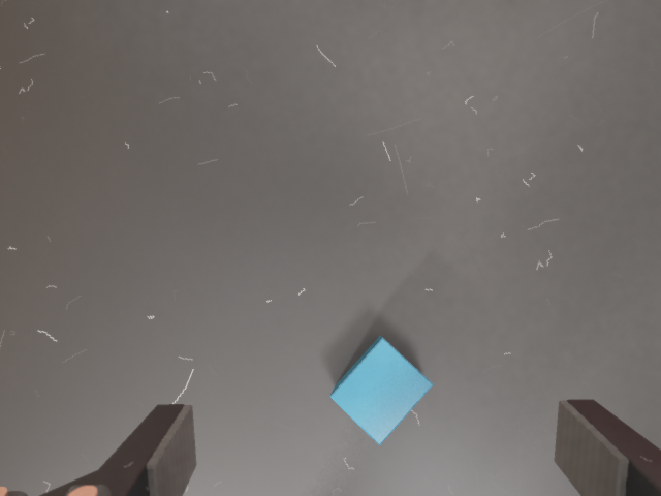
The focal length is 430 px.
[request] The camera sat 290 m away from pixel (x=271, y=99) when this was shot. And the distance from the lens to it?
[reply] 290 m can't be right. It looks like about 292mm.
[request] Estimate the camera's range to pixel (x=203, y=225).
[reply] That's 280mm.
